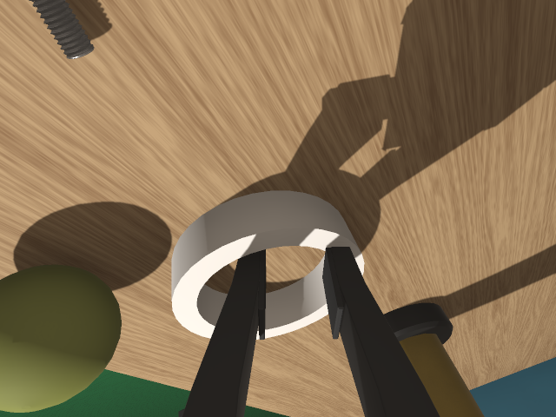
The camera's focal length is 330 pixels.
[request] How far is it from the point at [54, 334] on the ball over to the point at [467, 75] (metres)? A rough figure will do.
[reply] 0.19 m
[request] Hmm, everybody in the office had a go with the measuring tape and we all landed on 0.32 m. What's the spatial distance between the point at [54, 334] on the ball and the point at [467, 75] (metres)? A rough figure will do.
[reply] 0.32 m
